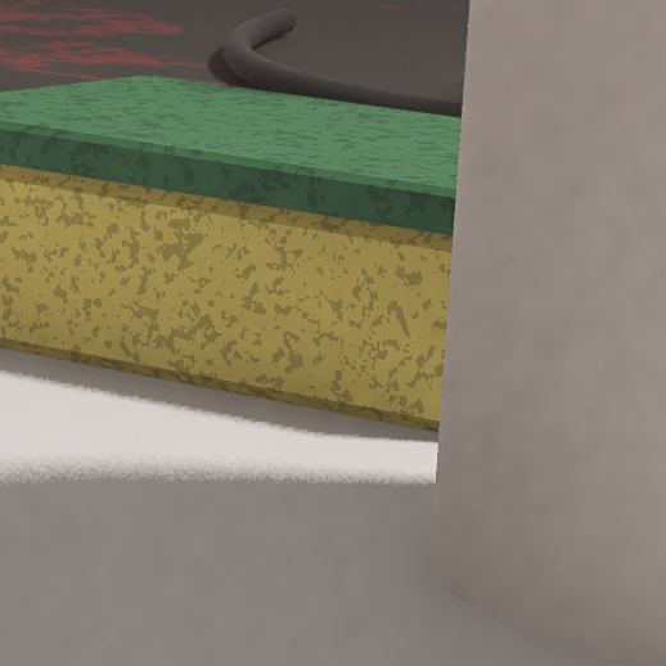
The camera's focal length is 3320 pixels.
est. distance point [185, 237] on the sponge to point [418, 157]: 33 millimeters
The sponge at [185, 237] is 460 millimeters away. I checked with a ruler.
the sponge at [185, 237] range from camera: 460 millimeters
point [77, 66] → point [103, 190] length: 374 millimeters
